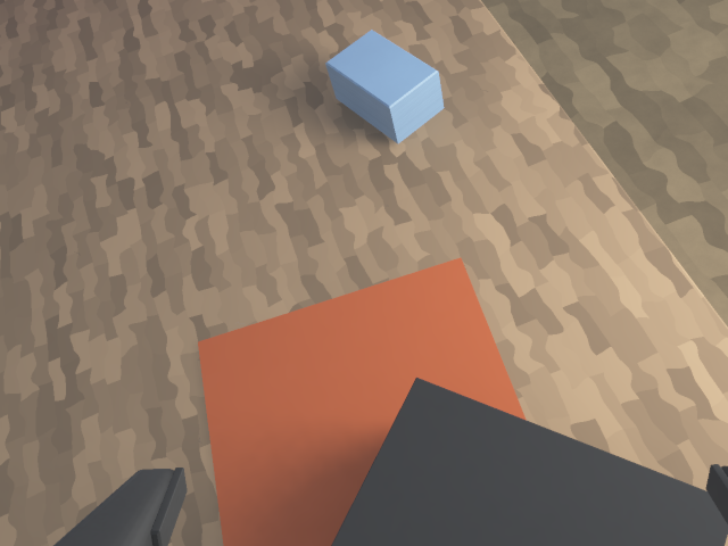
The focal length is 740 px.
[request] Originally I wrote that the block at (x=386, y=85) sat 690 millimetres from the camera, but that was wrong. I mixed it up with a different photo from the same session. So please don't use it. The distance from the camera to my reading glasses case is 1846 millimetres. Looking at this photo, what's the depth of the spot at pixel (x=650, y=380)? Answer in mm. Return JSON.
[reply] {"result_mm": 474}
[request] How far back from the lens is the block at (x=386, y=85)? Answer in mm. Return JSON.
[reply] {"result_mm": 607}
